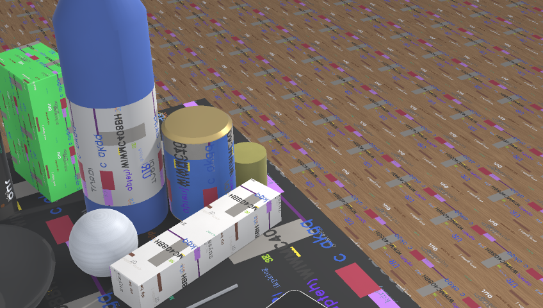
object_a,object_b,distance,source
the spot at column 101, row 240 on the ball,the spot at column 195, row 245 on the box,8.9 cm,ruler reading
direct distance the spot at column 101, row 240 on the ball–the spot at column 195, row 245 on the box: 8.9 cm
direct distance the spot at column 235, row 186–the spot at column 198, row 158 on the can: 7.4 cm
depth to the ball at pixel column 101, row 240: 75 cm
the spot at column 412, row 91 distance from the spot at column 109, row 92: 171.5 cm
